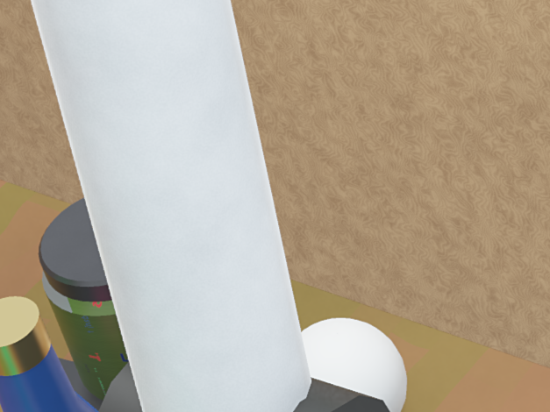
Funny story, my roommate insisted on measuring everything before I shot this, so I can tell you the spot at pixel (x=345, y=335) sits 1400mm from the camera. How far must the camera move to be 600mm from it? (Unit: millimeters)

It works out to 800mm.

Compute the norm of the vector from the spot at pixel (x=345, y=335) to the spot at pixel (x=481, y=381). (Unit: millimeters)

The segment joining the spot at pixel (x=345, y=335) and the spot at pixel (x=481, y=381) has a length of 112mm.

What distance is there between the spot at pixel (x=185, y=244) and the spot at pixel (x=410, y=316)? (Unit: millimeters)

From the spot at pixel (x=185, y=244) to the spot at pixel (x=410, y=316) it is 1327mm.

